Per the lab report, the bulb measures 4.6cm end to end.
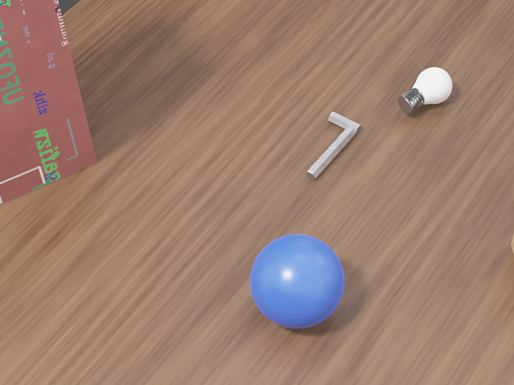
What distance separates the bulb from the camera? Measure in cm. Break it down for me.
Real size ~ 4.6 cm (your figure)
Opposite edges: (399, 97), (451, 80)
Size in pixels = sqrt((451 - 399)**2 + (97 - 80)**2) = 55 px
Focal length ~ 1020 px
Depth = focal length * real size / size in pixels = 1020 * 4.6 / 55 = 85.3 cm
